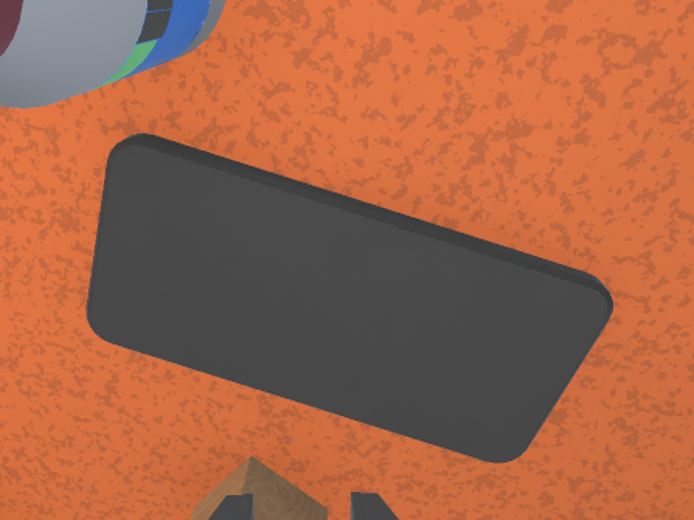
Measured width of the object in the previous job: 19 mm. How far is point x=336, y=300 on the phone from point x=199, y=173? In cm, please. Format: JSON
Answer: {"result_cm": 5.6}
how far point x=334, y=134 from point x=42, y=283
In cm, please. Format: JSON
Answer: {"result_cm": 11.4}
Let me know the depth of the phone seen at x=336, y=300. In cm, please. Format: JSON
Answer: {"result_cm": 17.4}
